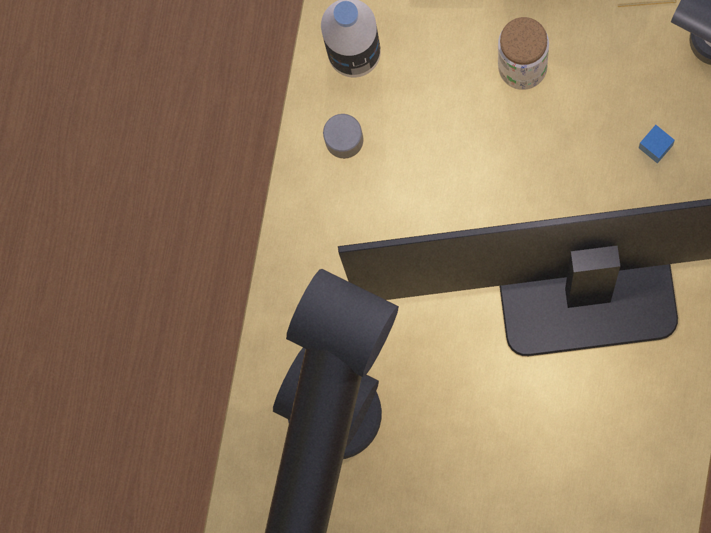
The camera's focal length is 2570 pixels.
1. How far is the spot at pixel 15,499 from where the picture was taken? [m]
4.19 m.
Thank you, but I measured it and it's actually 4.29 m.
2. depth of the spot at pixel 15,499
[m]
4.29 m.
